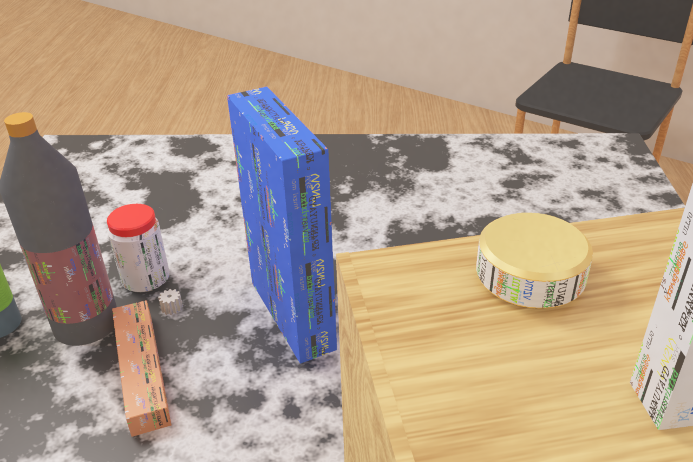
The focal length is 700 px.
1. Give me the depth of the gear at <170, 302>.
About 95.9 centimetres.
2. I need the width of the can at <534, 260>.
About 8.1 centimetres.
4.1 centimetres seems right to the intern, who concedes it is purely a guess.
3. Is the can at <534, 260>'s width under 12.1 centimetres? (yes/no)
Yes.
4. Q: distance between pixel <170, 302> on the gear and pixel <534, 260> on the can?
About 58.9 centimetres.
